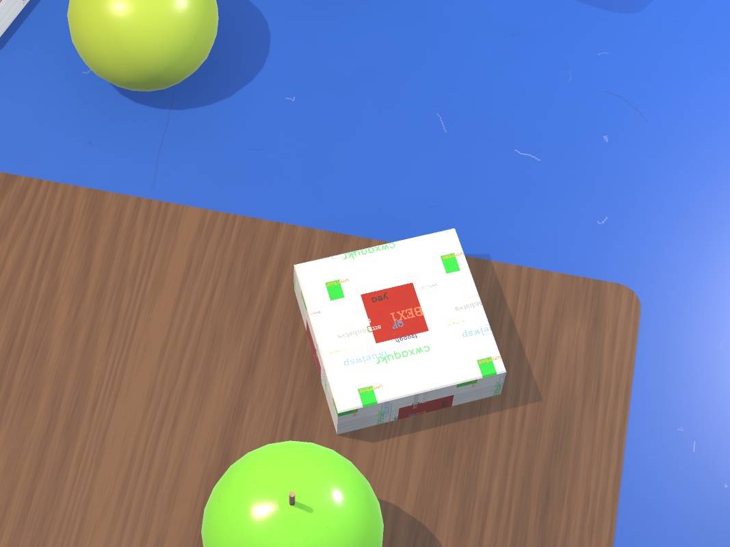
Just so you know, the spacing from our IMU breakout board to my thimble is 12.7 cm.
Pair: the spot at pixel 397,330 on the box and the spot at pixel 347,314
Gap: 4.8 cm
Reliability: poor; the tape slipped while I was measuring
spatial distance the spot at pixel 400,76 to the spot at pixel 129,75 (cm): 14.7
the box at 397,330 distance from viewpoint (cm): 72.9
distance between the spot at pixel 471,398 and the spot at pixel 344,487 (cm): 11.1
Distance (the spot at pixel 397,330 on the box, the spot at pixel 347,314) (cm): 2.5
